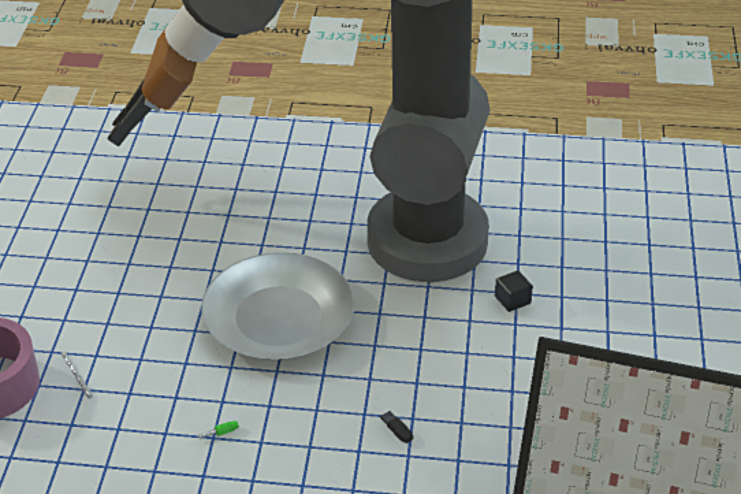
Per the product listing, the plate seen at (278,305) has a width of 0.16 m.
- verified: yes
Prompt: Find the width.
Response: 0.16 m

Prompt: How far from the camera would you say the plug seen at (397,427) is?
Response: around 1.34 m

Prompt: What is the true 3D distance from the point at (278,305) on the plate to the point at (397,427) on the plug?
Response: around 0.21 m

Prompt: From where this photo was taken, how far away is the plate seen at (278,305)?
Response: around 1.48 m

